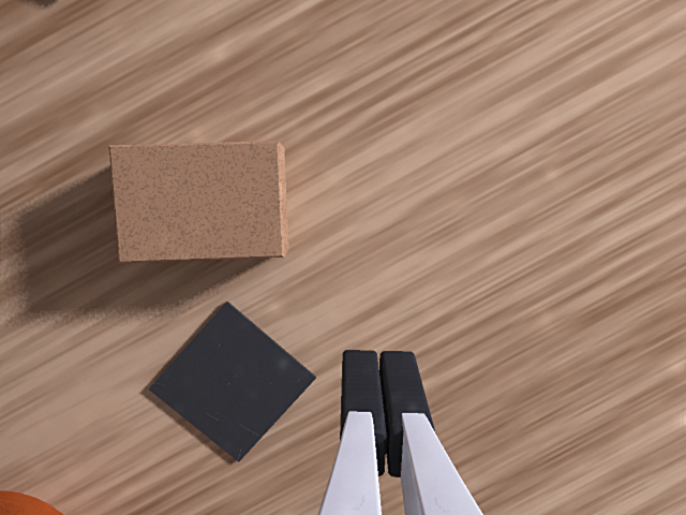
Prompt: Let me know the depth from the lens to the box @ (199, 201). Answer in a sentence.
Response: The depth is 18.6 cm.

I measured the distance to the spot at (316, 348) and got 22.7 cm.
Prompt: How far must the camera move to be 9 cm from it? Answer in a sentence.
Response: It works out to 13.7 cm.

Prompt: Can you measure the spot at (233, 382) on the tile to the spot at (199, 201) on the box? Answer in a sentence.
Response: I get 8.5 cm.

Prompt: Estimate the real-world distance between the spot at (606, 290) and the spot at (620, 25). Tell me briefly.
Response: 11.5 cm

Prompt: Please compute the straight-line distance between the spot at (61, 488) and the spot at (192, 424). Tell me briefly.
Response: 6.7 cm

